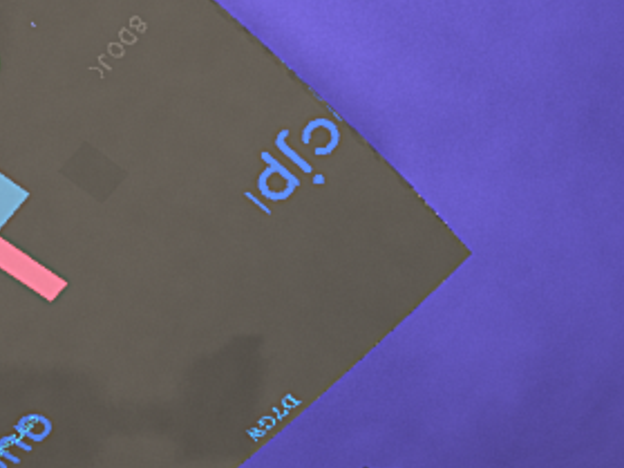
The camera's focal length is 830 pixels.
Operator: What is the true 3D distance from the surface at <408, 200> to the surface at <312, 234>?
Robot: Around 2.2 cm.
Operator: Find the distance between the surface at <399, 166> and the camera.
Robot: Around 22.5 cm.
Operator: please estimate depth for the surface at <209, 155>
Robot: Around 16.1 cm.
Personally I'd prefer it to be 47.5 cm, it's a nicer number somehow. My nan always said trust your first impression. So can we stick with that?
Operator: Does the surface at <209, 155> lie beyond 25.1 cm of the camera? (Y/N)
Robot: N.
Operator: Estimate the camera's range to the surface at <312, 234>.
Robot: Around 17.6 cm.
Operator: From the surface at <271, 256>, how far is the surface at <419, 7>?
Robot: Around 7.8 cm.
